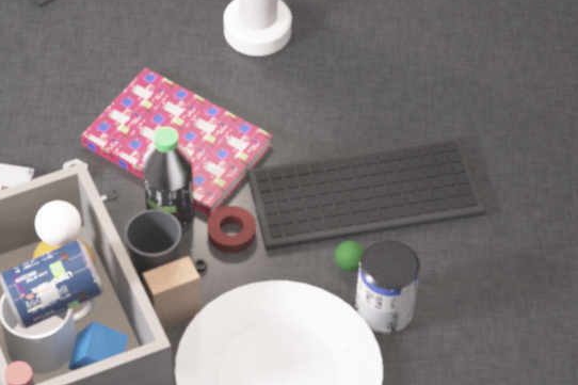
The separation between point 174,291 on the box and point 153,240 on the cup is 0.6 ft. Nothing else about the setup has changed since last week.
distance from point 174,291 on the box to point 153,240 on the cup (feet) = 0.6
